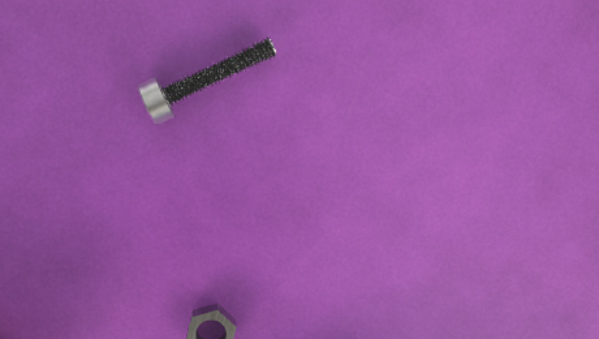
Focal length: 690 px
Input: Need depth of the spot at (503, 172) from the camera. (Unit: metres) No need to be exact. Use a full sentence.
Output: The distance between the lens and the spot at (503, 172) is 0.2 m.
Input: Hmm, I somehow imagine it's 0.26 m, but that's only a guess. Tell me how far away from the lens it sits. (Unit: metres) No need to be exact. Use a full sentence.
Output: The distance from the camera to the spot at (503, 172) is 0.2 m.
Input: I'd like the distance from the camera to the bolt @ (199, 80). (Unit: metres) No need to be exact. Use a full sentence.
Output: The bolt @ (199, 80) sits 0.18 m from the camera.
